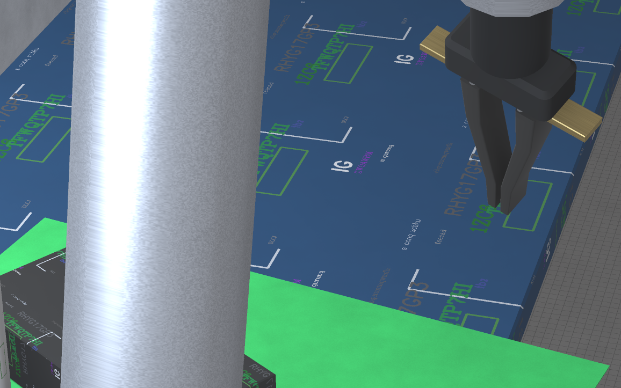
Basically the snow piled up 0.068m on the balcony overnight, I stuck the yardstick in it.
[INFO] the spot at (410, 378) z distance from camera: 1.356m
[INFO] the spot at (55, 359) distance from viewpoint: 1.306m
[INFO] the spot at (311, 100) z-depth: 1.705m
